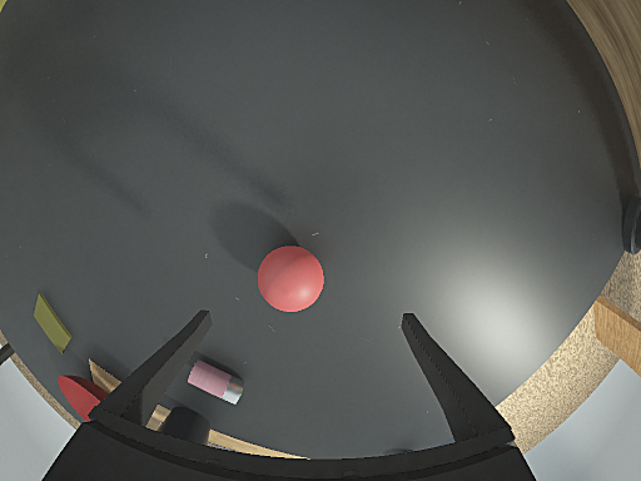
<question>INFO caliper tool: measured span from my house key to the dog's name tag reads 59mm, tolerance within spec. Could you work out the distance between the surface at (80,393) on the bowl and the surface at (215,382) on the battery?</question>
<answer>338mm.</answer>
